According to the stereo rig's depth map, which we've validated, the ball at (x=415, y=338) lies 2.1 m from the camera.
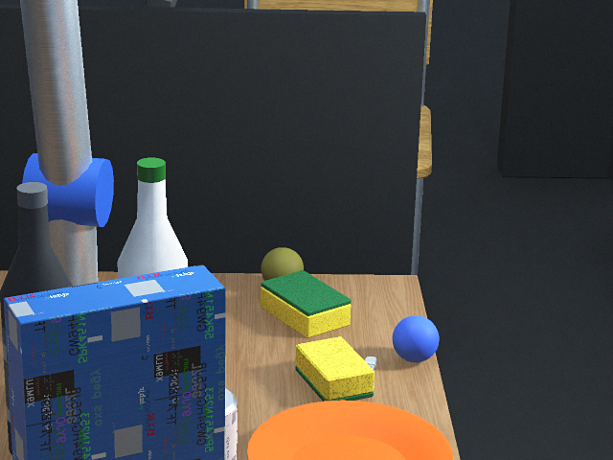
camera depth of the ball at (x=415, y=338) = 2.1 m.
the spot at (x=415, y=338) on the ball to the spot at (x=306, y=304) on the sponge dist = 0.2 m.
